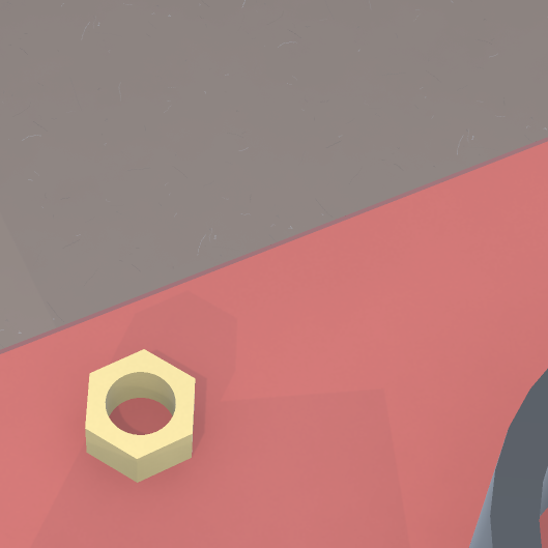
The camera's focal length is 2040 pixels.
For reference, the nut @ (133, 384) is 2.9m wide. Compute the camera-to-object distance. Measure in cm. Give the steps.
2.9m can't be right, so I'll go by the picture.
Actual span ≈ 1.9 cm
Endpoints: (86, 413), (193, 418)
Span in the image = √((193 - 86)² + (418 - 413)²) = 107 px
Distance from the camera = focal length · actual span / span in the image = 2040 · 1.9 / 107 = 36.2 cm
